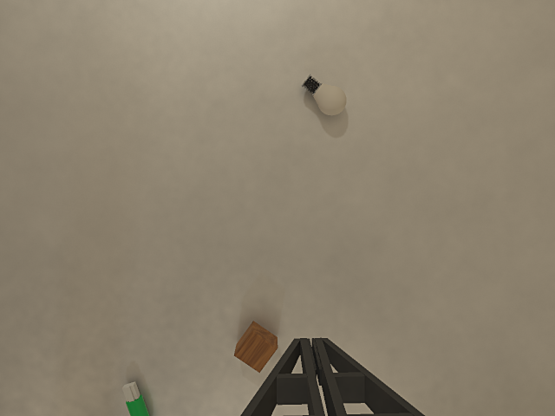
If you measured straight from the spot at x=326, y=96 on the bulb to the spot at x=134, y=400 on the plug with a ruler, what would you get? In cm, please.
34

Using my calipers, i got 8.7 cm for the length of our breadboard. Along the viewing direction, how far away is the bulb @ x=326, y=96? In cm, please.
39.8

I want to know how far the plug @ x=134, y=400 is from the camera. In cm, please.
43.9

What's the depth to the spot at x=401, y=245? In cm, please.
43.6

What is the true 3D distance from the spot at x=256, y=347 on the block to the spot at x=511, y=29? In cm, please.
37.5

